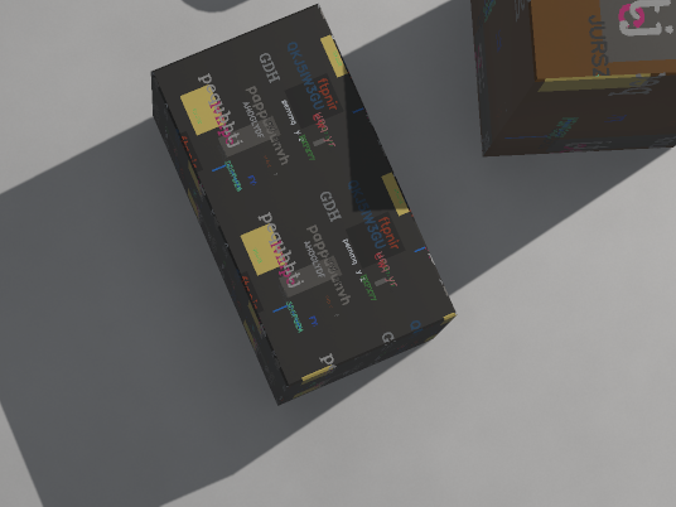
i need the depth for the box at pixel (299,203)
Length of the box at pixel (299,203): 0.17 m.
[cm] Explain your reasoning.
Actual size = 17.0 cm, as given
Endpoints: (229, 39), (369, 364)
Apparent size = √((369 − 229)² + (364 − 39)²) = 354 px
Focal length ≈ 2280 px
Depth = focal length × actual size ÷ apparent size = 2280 × 17.0 ÷ 354 = 109.5 cm
